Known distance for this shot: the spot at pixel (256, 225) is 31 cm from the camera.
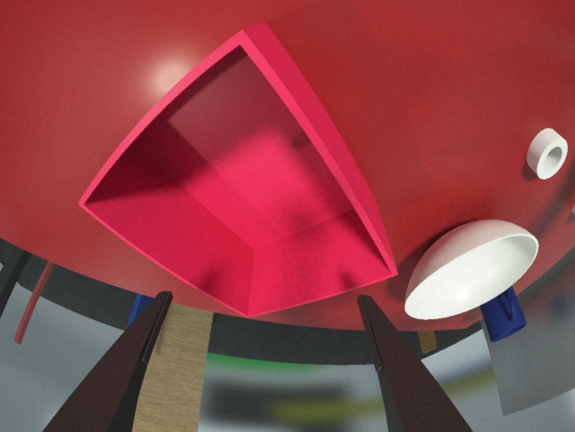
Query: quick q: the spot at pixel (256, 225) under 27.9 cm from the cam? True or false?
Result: False.
